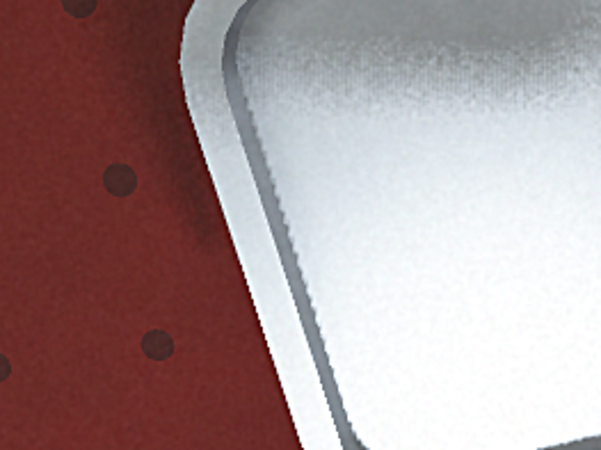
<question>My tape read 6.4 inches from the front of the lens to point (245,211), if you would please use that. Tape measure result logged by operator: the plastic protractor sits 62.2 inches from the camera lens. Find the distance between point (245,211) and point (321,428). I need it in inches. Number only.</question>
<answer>1.5</answer>
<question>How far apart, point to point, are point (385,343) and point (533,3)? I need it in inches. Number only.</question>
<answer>2.4</answer>
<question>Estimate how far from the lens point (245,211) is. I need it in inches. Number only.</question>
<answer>6.4</answer>
